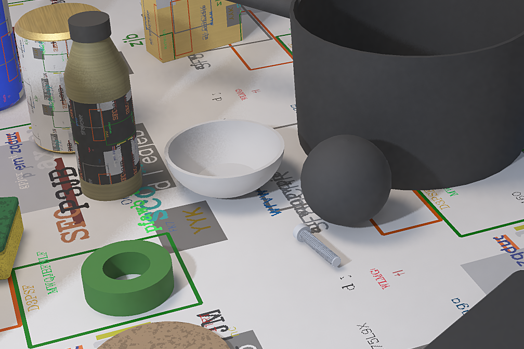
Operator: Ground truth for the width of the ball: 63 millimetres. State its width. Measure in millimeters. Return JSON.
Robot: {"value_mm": 63}
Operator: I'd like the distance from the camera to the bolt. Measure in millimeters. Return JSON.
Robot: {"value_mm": 711}
